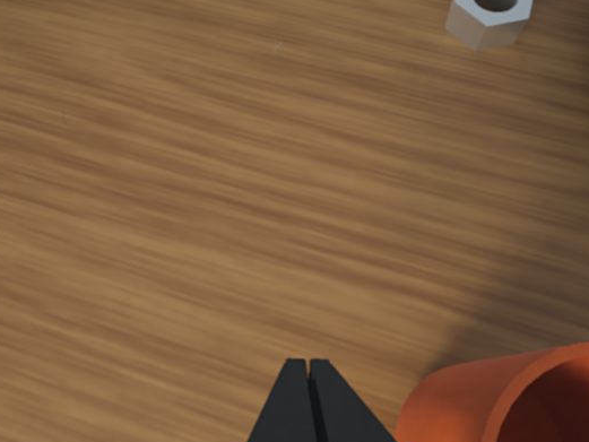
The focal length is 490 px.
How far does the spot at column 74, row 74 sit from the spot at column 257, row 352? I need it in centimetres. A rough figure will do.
19 cm.
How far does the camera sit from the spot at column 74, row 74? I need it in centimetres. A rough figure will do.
28 cm.
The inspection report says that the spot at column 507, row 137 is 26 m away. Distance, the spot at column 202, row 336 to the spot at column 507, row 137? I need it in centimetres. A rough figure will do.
18 cm.
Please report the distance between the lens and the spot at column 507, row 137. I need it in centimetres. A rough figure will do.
About 26 cm, going by the photo. Is 26 m a typo?
